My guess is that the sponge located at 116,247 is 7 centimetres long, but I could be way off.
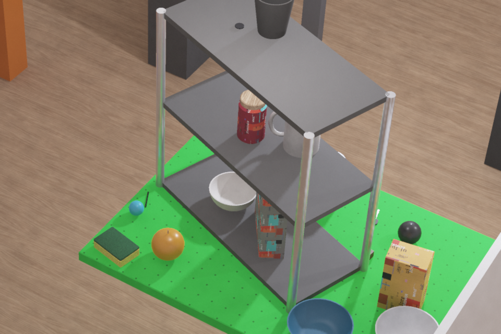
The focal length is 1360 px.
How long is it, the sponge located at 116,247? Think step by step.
Distance from the camera ≈ 315.3 cm
Opposite edges: (100, 234), (132, 259)
Size in the image = √((132 - 100)² + (259 - 234)²) = 41 px
Physical size = distance from the camera × size in the image / focal length = 315.3 × 41 / 1360 = 9.5 cm
